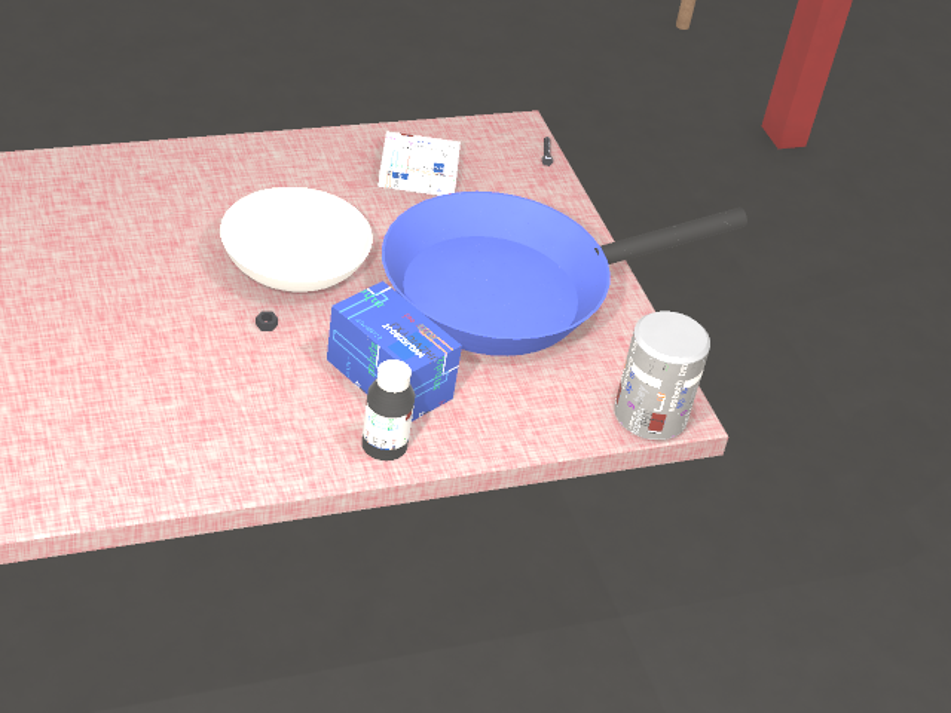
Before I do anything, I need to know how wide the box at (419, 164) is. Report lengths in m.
0.08
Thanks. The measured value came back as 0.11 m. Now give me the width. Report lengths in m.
0.11
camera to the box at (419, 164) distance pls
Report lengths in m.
2.53
